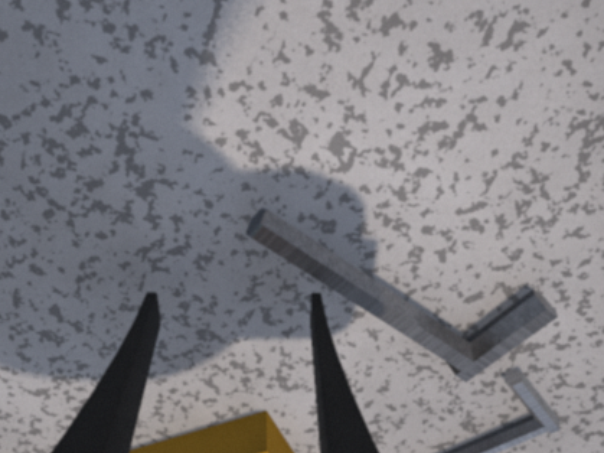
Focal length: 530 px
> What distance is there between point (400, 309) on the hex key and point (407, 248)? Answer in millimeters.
Approximately 15 mm.
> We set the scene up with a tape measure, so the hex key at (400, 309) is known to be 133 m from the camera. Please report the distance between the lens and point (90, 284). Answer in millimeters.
Approximately 131 mm.
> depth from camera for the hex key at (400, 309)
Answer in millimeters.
About 133 mm, going by the photo. Is 133 m a typo?
